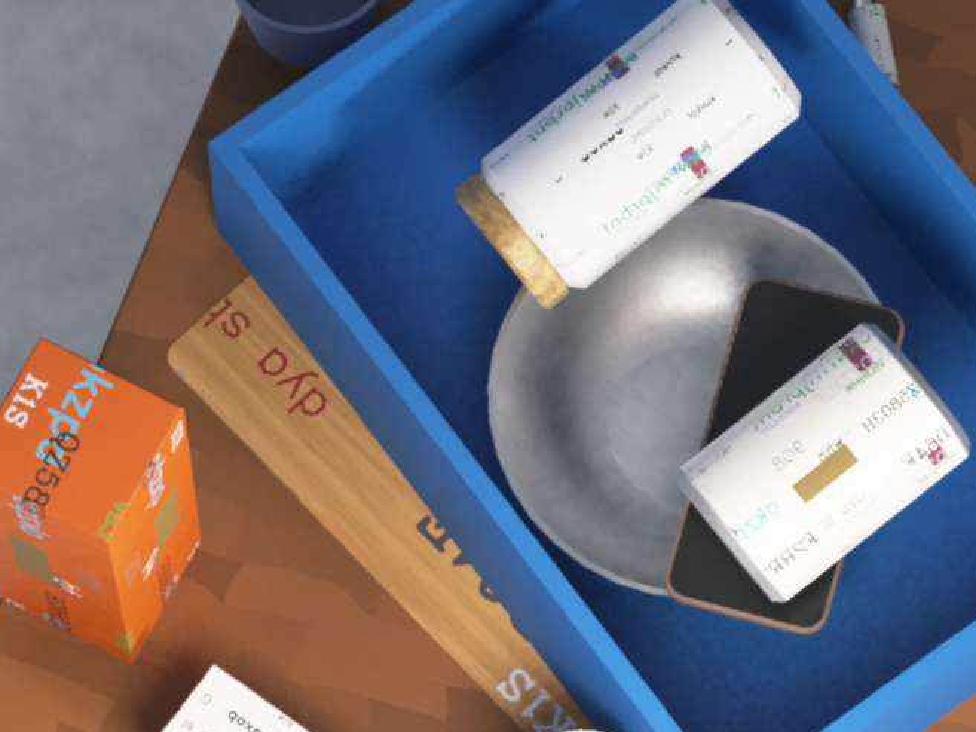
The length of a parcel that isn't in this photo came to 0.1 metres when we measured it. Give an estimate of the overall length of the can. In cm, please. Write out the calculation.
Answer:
Depth ≈ 237.2 cm
Opposite edges: (723, 542), (924, 382)
Size in pixels = √((924 − 723)² + (542 − 382)²) = 257 px
Focal length ≈ 5540 px
Real size = depth × size in pixels ÷ focal length = 237.2 × 257 ÷ 5540 = 11.0 cm
